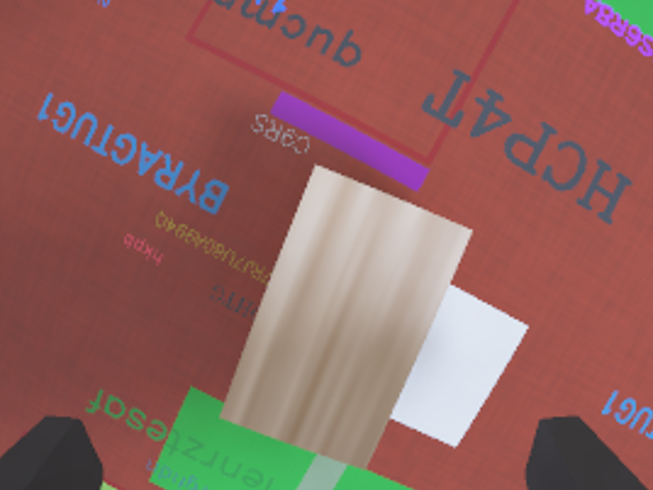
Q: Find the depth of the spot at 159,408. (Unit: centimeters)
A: 12.5
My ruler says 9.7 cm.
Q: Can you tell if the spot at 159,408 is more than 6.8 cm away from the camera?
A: Yes.
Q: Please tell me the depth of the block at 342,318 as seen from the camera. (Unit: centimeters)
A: 6.6
